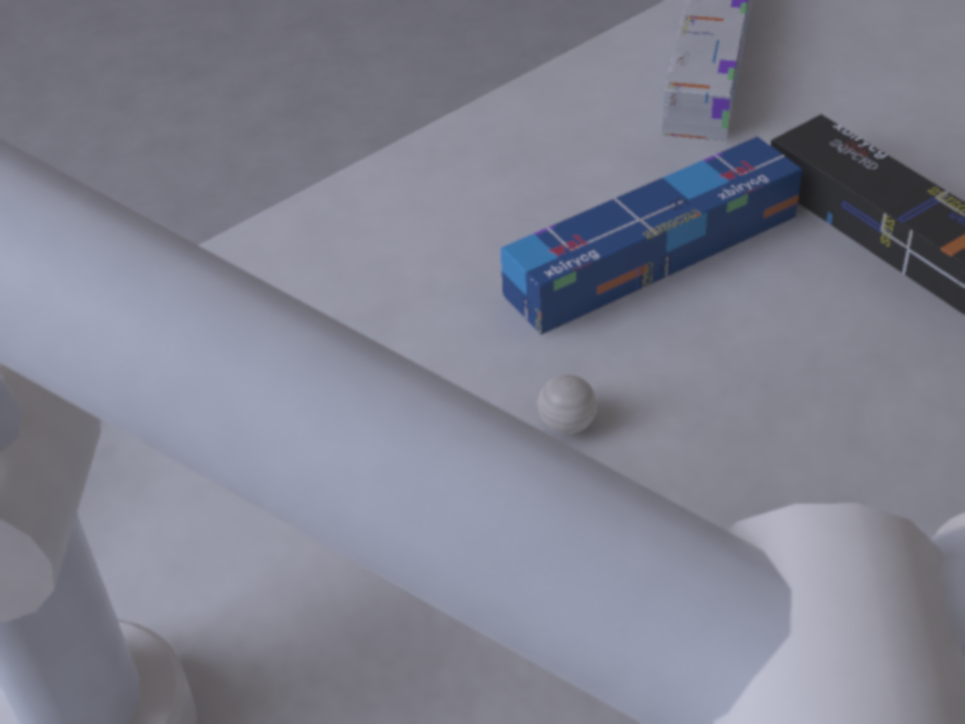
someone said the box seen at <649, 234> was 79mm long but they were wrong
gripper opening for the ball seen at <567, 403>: 32mm
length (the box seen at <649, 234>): 204mm
